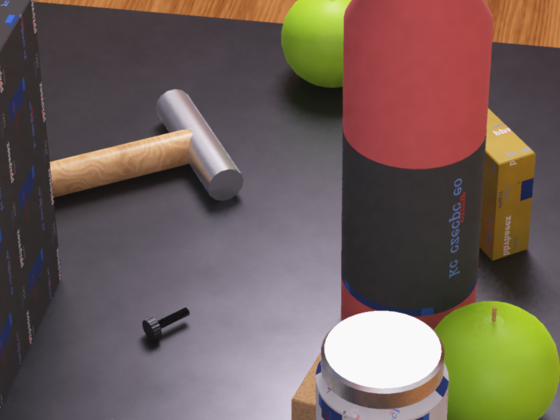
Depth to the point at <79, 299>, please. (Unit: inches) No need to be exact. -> Its depth is about 52 inches.
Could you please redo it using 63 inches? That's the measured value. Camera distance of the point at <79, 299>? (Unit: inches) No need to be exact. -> It's 63 inches, as stated.
